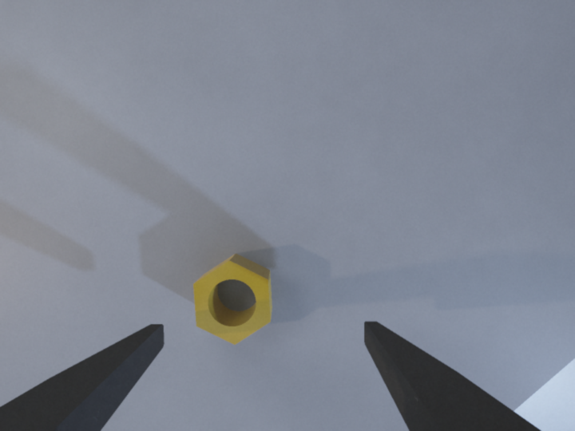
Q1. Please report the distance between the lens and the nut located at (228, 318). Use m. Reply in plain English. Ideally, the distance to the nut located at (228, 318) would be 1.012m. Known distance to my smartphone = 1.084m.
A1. Somewhere near 0.152m.

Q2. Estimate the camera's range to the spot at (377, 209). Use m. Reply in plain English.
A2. It's about 0.162m away.

